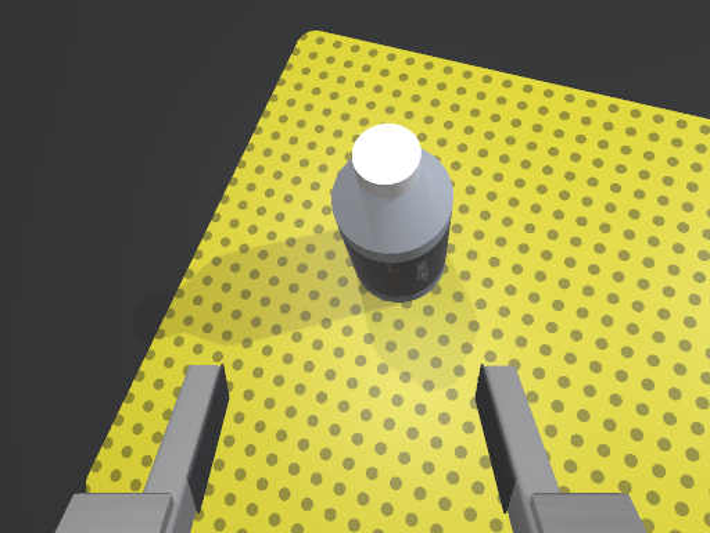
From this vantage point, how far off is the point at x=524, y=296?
341 mm.

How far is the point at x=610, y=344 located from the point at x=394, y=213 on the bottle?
177 mm.

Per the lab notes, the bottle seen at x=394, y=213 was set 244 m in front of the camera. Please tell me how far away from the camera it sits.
About 244 mm, going by the photo. Is 244 m a typo?

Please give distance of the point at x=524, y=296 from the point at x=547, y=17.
224 mm.

